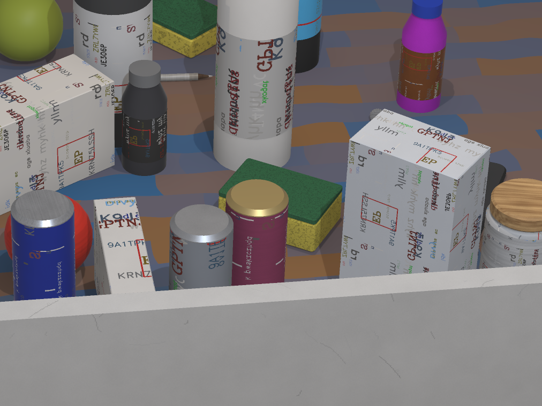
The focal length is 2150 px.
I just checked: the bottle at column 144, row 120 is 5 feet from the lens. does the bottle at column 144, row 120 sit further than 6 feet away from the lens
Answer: no
